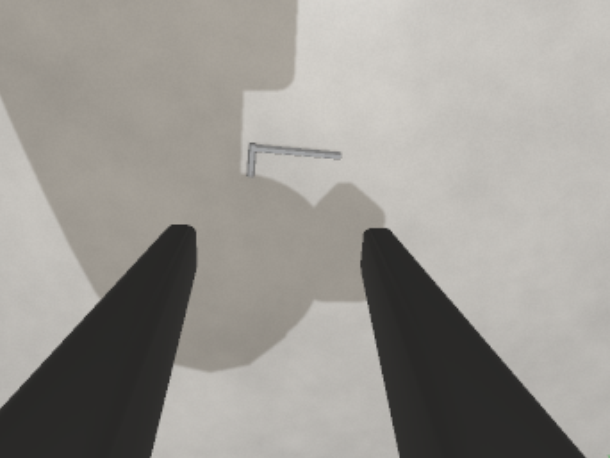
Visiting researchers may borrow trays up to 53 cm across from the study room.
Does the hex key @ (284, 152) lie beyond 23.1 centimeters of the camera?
no

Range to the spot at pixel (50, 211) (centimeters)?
19.4

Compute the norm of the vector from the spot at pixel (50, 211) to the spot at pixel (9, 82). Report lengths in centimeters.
5.1

